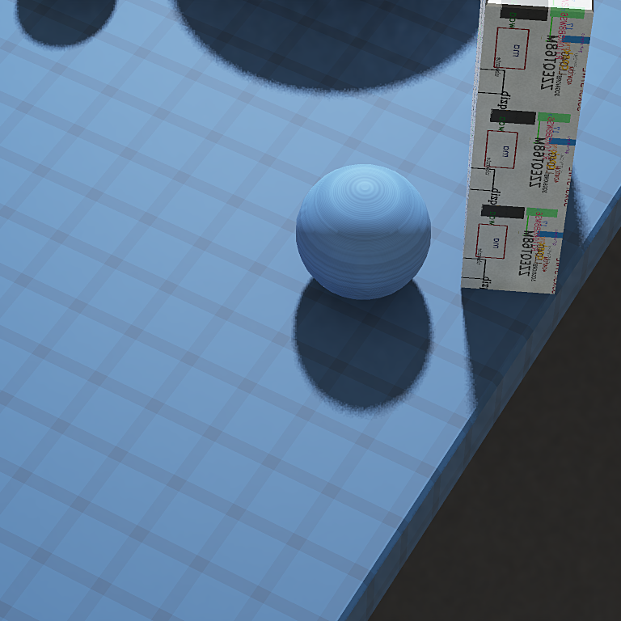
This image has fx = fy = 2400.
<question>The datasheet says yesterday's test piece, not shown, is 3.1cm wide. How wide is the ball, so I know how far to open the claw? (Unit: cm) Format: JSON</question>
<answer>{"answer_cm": 5.2}</answer>
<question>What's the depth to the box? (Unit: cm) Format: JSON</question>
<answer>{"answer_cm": 88.2}</answer>
